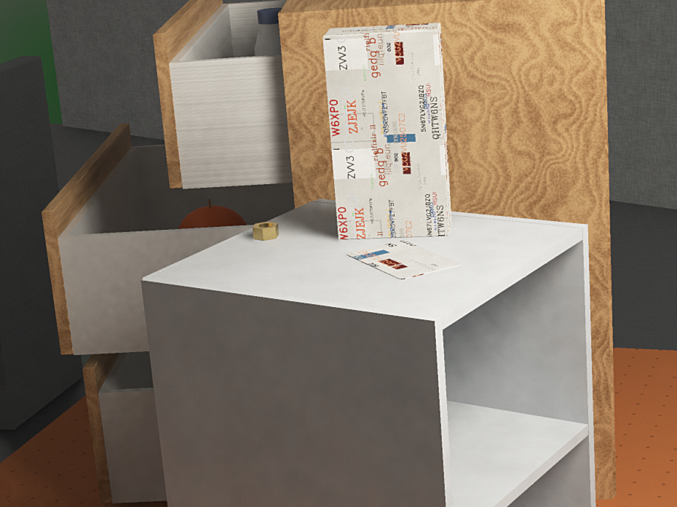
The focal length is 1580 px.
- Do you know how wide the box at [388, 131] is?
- Close to 0.3 ft.
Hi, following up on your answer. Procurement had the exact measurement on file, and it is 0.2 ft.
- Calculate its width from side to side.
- It's 0.2 ft, as stated.
